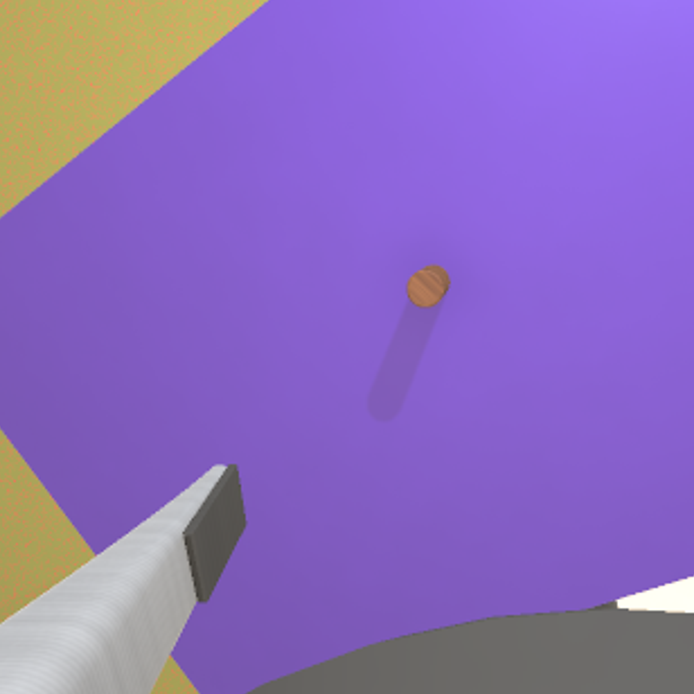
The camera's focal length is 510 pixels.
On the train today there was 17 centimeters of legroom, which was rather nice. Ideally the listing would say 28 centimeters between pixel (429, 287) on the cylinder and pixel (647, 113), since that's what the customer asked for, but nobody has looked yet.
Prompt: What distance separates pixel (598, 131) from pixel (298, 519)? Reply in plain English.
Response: The segment joining pixel (598, 131) and pixel (298, 519) has a length of 36.9 centimeters.

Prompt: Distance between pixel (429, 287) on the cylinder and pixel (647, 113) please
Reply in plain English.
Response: The vector from pixel (429, 287) on the cylinder to pixel (647, 113) has a length of 16.8 centimeters.

